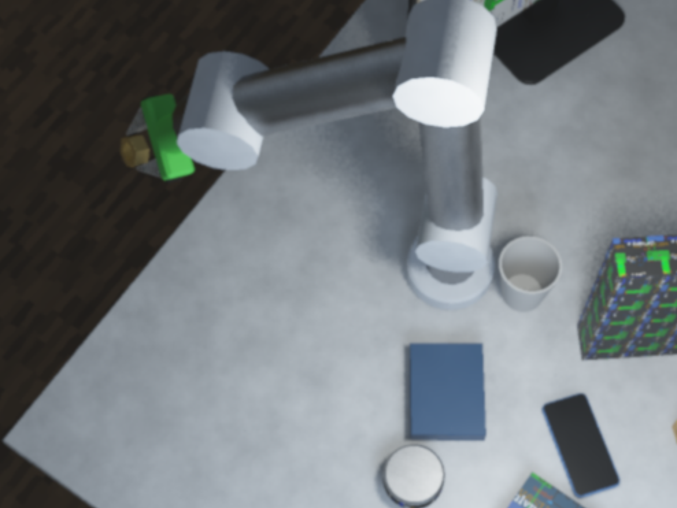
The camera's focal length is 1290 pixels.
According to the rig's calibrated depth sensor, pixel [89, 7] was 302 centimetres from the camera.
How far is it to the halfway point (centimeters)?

151

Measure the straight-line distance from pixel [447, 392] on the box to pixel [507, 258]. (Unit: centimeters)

20

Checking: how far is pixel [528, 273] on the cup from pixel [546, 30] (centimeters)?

41

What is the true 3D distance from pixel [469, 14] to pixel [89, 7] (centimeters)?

189

